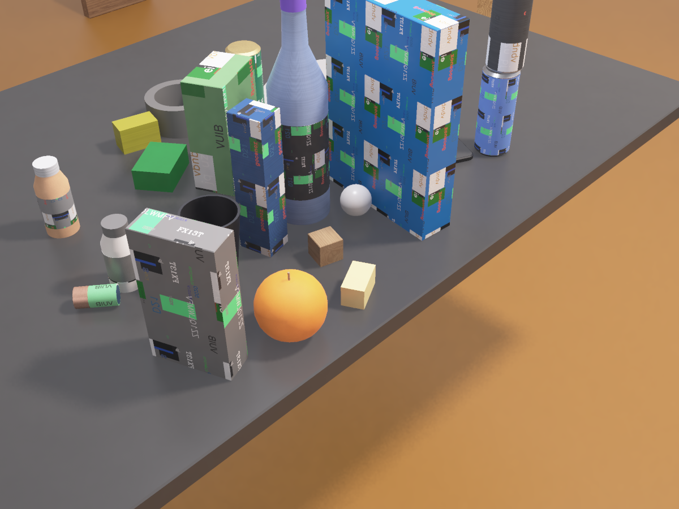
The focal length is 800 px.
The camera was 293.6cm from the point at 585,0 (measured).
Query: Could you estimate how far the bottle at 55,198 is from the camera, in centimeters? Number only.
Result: 86.4
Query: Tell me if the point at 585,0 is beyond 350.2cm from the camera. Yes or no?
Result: no
